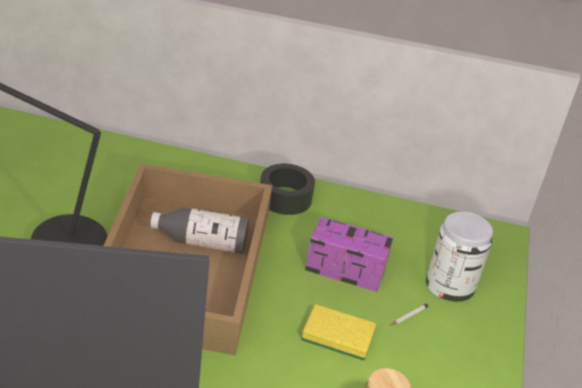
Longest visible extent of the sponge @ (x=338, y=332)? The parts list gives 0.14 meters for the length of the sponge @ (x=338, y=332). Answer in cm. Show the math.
Actual size = 14.0 cm (given)
So the length is 14.0 cm.
